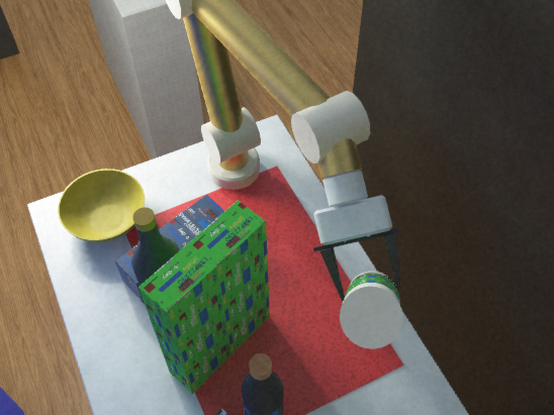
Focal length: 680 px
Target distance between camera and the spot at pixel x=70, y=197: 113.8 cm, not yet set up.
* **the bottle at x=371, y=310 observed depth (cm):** 83.4
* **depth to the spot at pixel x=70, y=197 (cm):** 128.8
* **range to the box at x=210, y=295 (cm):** 93.7
